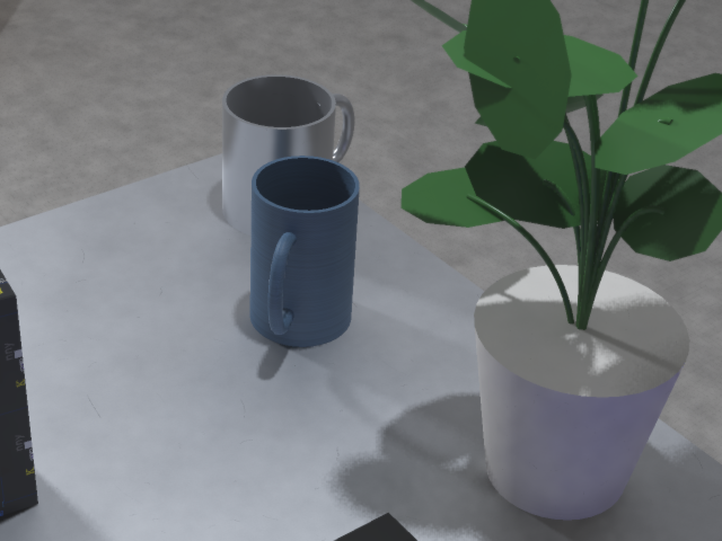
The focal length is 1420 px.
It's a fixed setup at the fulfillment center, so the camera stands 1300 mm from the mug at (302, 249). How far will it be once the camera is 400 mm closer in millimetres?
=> 900 mm
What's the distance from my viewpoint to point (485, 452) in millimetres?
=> around 1221 mm
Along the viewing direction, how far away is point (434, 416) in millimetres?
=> around 1293 mm
